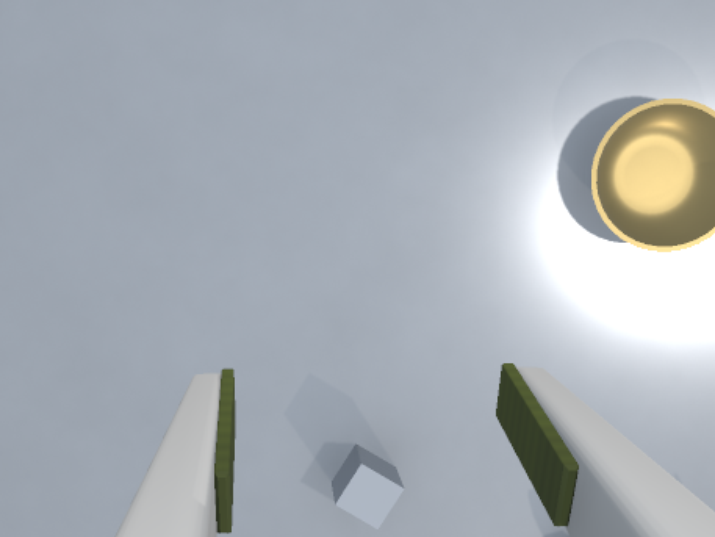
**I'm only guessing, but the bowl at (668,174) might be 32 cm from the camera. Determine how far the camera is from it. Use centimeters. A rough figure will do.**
The bowl at (668,174) sits 44 cm from the camera.

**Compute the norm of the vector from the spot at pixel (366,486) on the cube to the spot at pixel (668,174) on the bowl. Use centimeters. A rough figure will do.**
Measured in 3D, the distance from the spot at pixel (366,486) on the cube to the spot at pixel (668,174) on the bowl is 25 cm.

